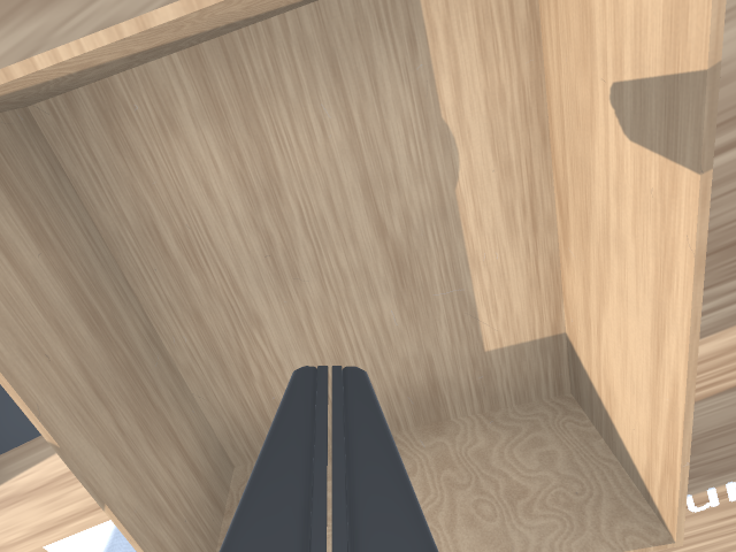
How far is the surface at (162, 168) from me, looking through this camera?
14.2cm.
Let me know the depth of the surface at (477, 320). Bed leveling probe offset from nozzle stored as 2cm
17.9cm.
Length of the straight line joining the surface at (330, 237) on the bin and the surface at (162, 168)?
6cm.
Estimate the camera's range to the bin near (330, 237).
15.8cm.
